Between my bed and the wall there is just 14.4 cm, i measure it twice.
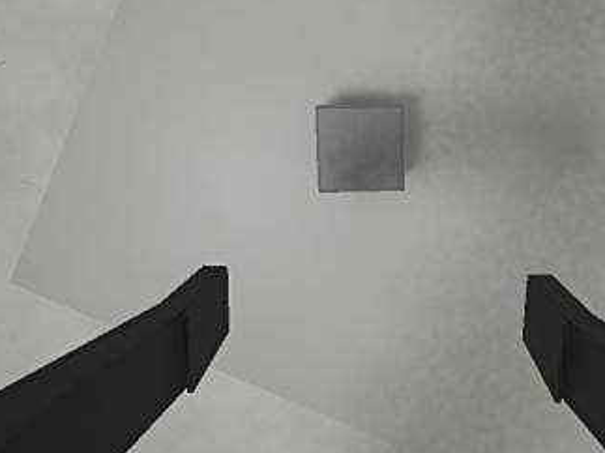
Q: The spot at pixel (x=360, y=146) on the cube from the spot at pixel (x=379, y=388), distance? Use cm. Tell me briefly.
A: Somewhere around 14.6cm.
